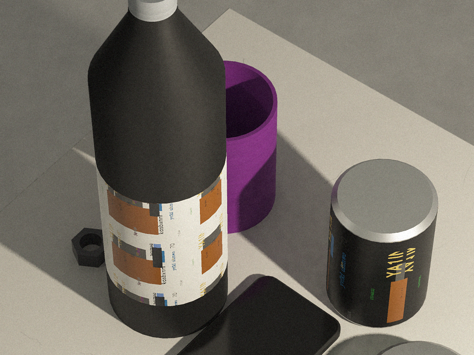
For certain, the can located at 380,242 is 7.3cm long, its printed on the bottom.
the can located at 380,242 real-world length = 7.3cm
